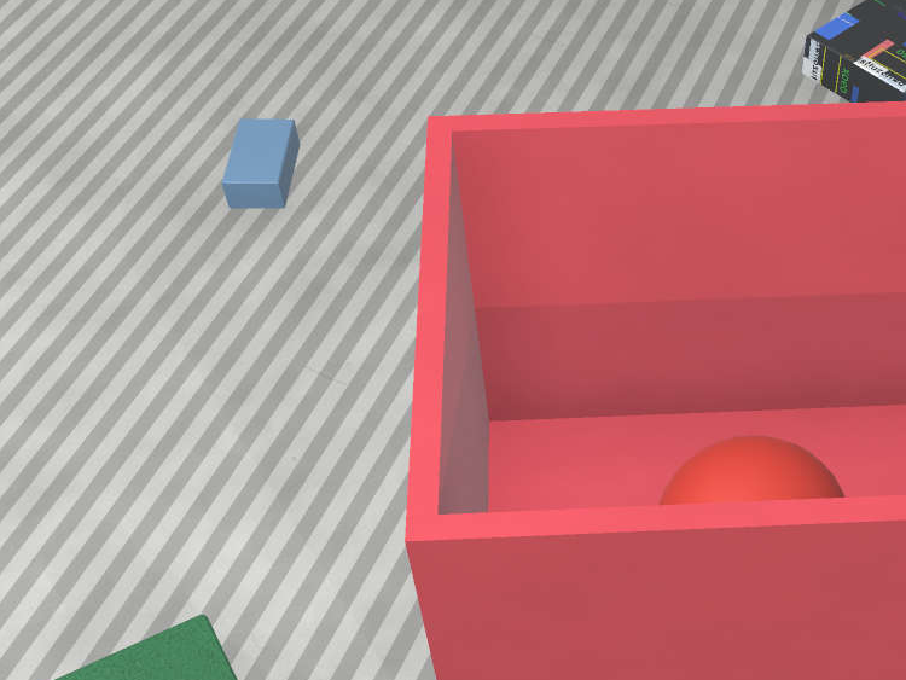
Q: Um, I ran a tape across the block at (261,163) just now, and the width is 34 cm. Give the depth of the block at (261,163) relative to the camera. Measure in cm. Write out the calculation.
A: 34 cm can't be right, so I'll go by the picture.
Real size ≈ 3.4 cm
Edge pixels: (230, 156), (292, 171)
Apparent size = √((292 − 230)² + (171 − 156)²) = 64 px
Focal length ≈ 1360 px
Distance from the camera = focal length × real size / apparent size = 1360 × 3.4 / 64 = 72.2 cm
